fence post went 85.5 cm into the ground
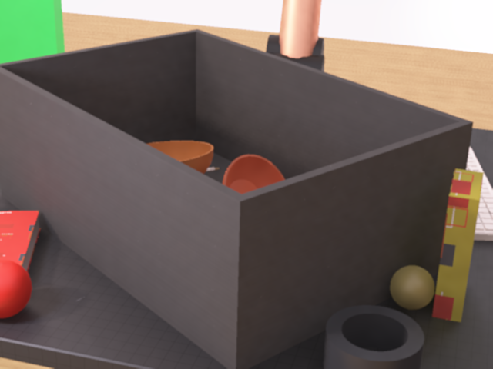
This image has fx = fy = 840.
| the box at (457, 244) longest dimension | 19.1 cm. |
